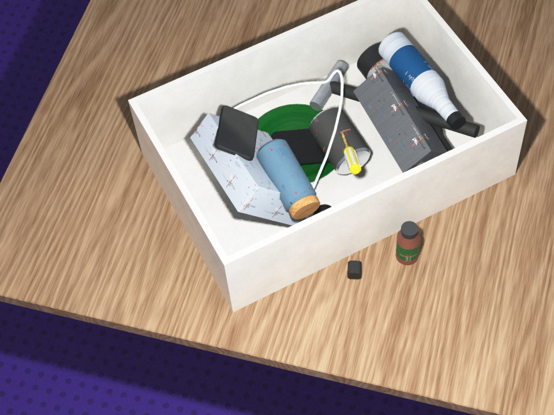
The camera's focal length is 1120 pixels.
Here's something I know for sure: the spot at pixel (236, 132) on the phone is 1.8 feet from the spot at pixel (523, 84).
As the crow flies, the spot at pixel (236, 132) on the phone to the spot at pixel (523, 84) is 1.8 feet.
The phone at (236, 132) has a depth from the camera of 5.8 feet.
